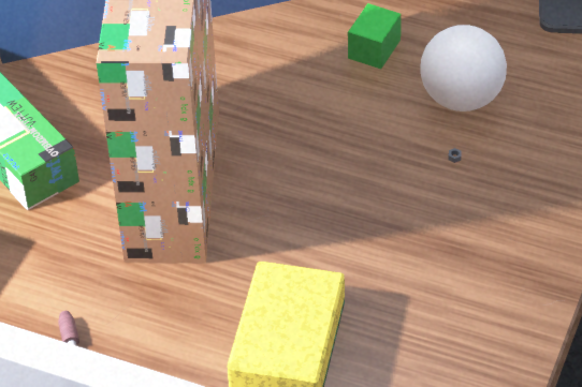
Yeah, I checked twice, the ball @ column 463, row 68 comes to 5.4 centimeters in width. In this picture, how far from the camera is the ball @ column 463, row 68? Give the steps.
True span = 5.4 cm, as given
Endpoints: (426, 49), (501, 87)
Apparent span = √((501 - 426)² + (87 - 49)²) = 84 px
Focal length ≈ 1840 px
Distance from the camera = focal length × true span / apparent span = 1840 × 5.4 / 84 = 118.3 cm
